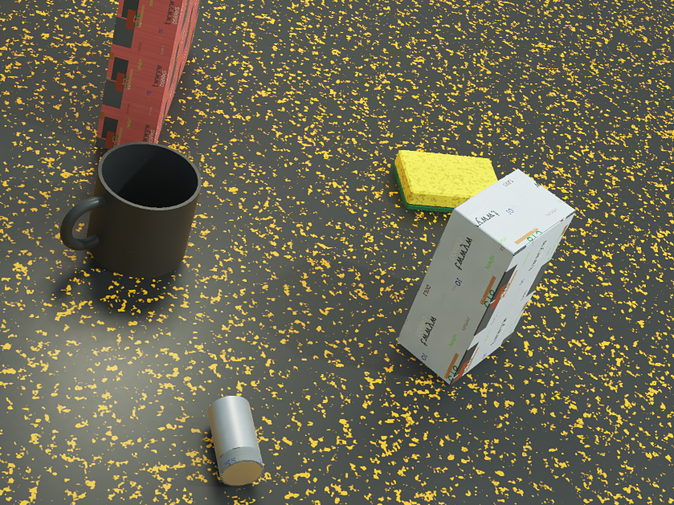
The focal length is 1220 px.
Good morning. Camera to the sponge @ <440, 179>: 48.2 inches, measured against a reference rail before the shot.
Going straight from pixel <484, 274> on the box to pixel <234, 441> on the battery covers 9.4 inches.
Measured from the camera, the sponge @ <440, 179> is 48.2 inches away.
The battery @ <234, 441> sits 35.9 inches from the camera.
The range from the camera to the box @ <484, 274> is 38.6 inches.
